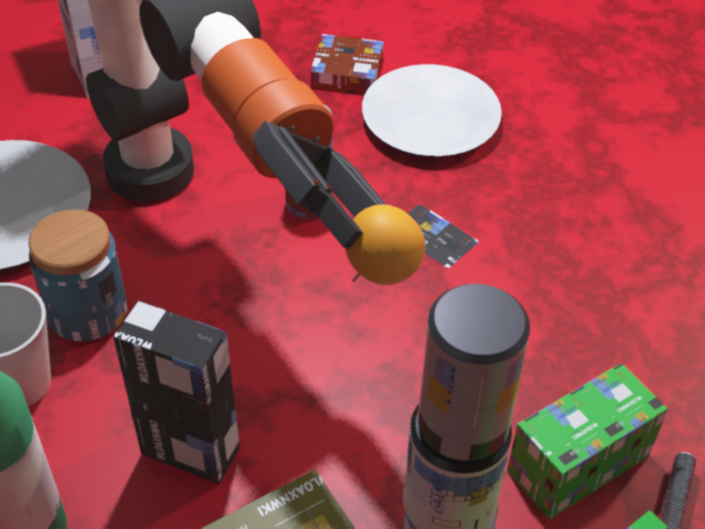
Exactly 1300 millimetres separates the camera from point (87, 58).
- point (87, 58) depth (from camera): 1300 millimetres.
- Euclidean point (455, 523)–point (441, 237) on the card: 440 millimetres.
